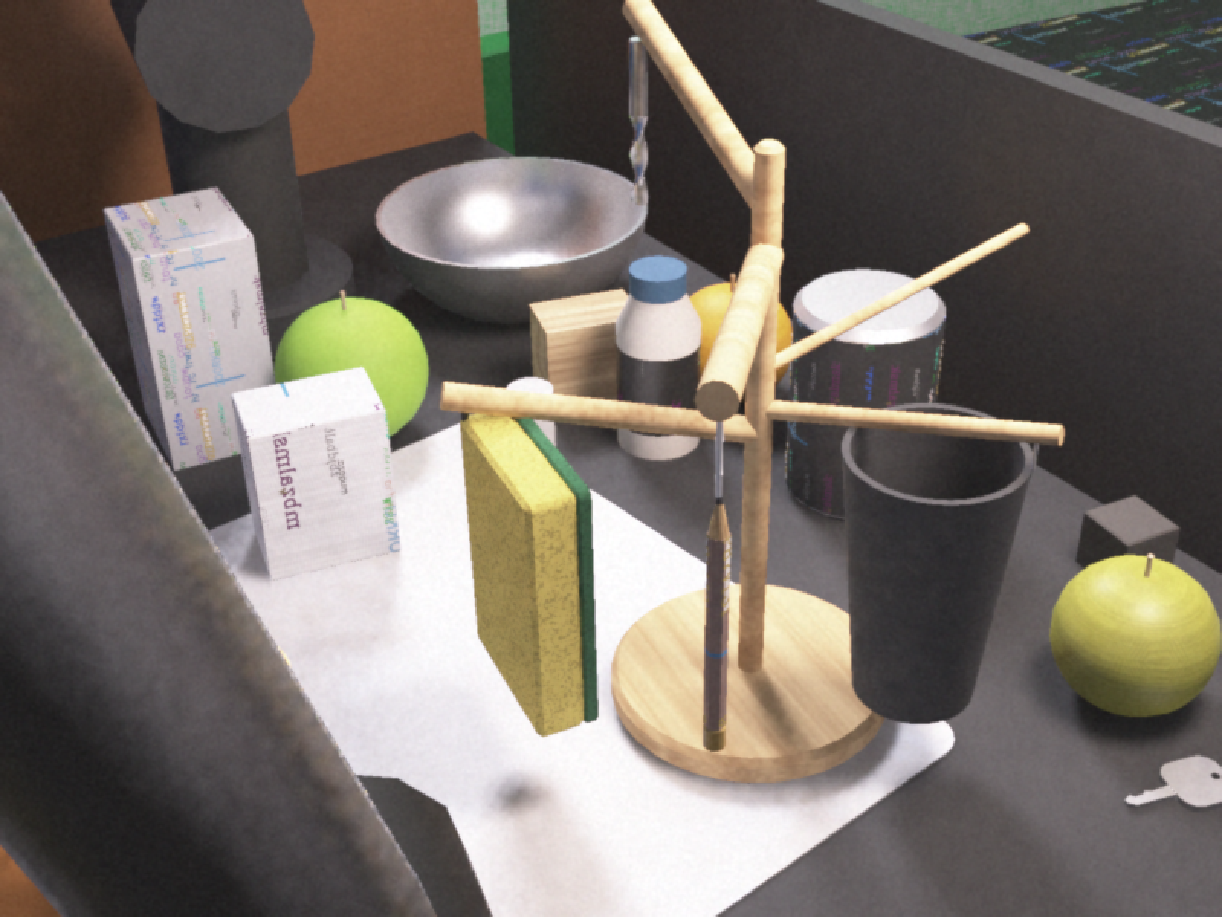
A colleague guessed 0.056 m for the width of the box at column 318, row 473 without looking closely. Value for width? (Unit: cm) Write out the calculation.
Depth ~ 75.0 cm
Endpoints: (248, 486), (389, 461)
Apparent size = sqrt((389 - 248)**2 + (486 - 461)**2) = 143 px
Focal length ~ 1580 px
Physical size = depth * apparent size / focal length = 75.0 * 143 / 1580 = 6.8 cm
